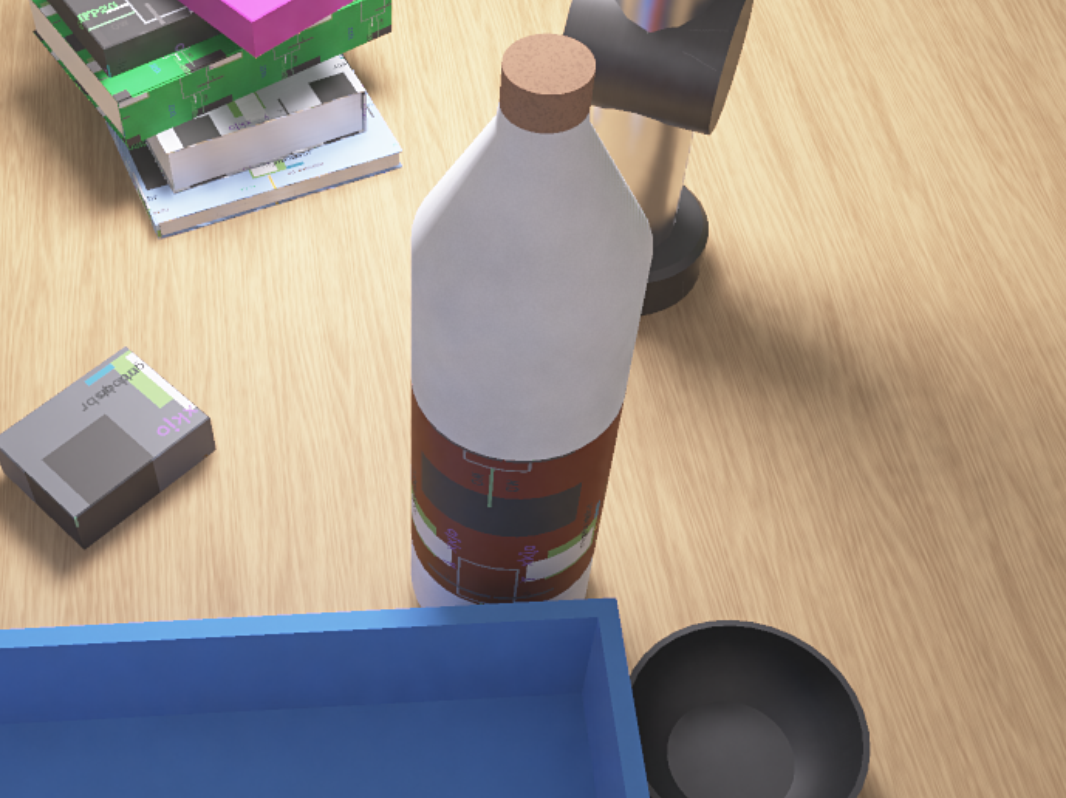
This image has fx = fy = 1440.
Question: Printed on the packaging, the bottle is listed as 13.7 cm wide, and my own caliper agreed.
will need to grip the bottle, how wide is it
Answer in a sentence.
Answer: It's 13.7 cm.

